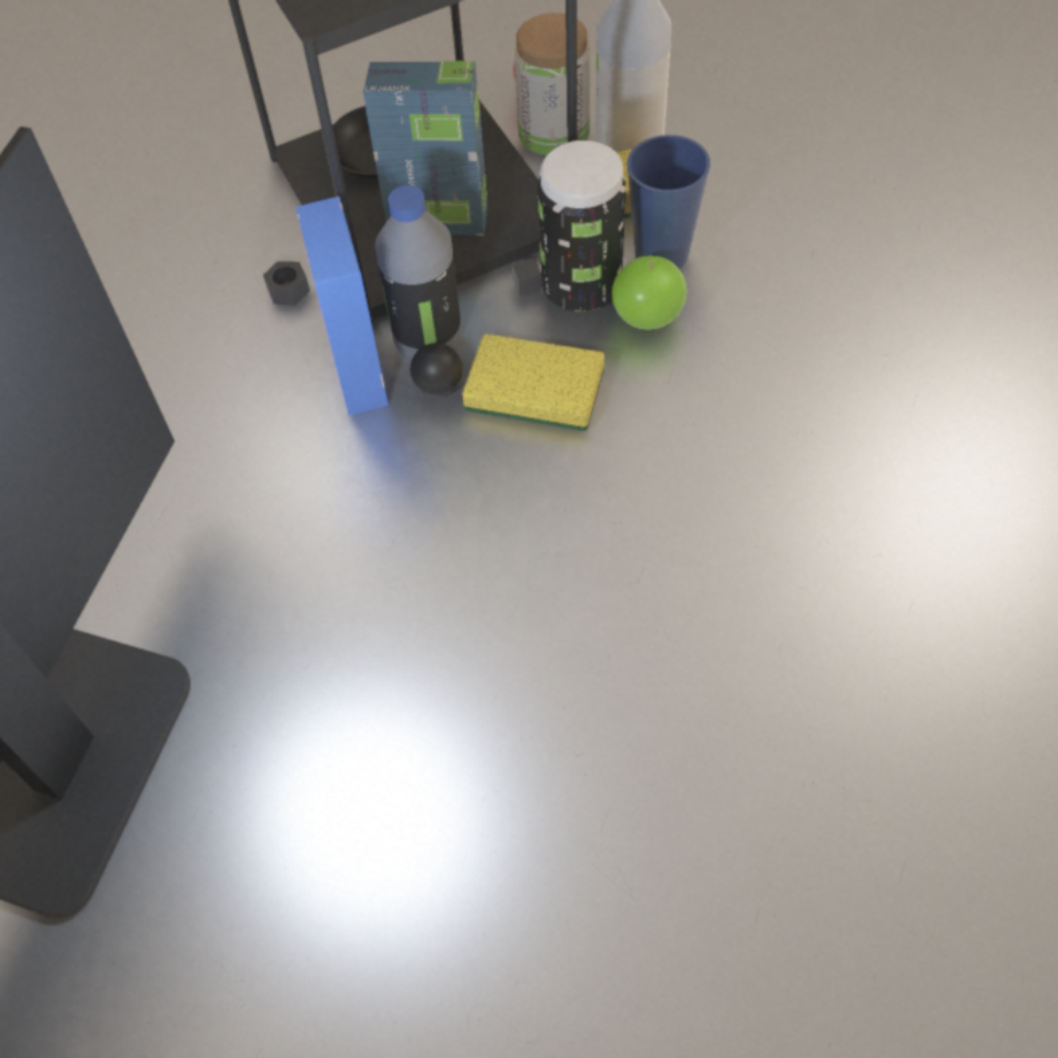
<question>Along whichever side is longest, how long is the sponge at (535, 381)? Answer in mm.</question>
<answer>114 mm</answer>
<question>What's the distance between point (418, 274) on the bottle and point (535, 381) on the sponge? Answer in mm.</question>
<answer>141 mm</answer>
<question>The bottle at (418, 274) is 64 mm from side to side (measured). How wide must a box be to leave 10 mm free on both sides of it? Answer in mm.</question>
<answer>84 mm</answer>
